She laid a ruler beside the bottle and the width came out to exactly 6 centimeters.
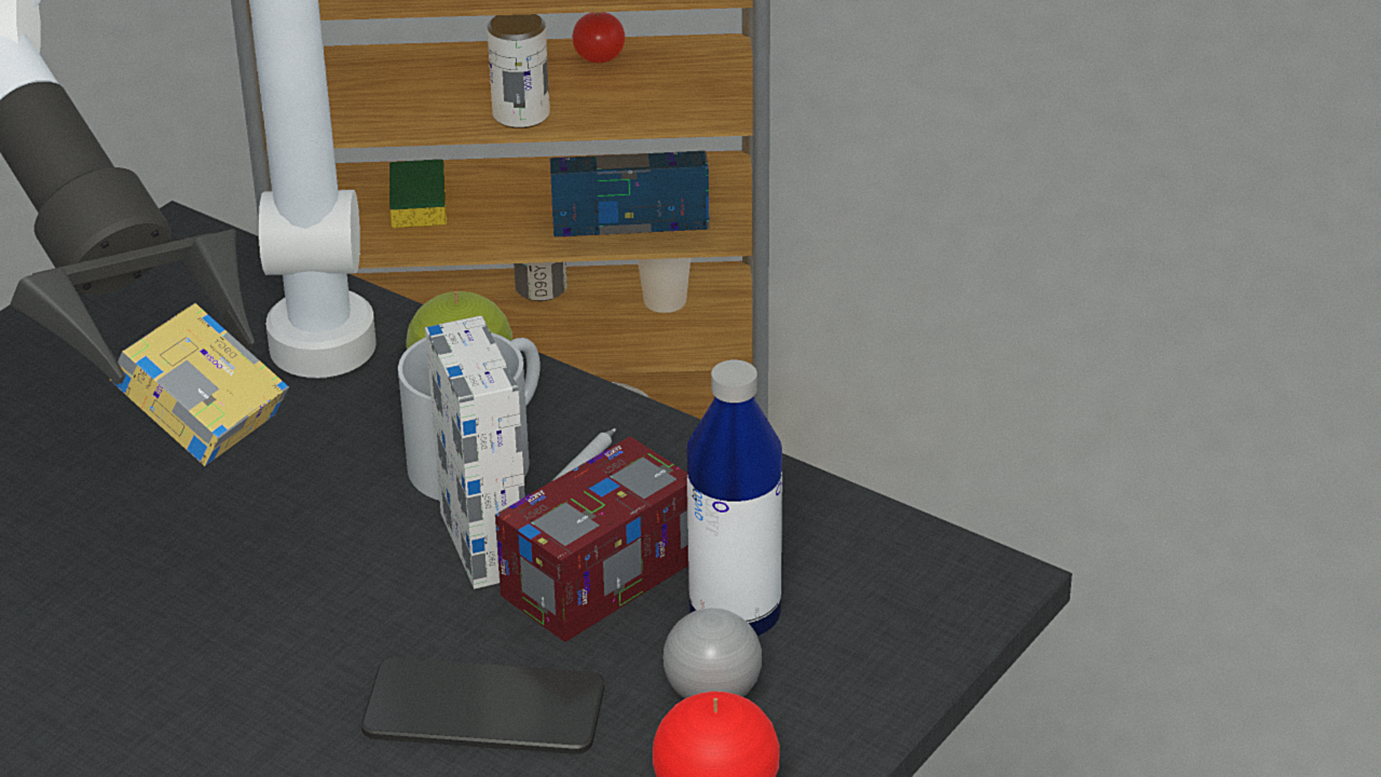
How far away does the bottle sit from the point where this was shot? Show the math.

True span = 6.0 cm, as given
Edge pixels: (687, 498), (781, 498)
Apparent span = 781 - 687 = 94 px
Focal length ~ 2780 px
Depth = focal length * true span / apparent span = 2780 * 6.0 / 94 = 177.4 cm
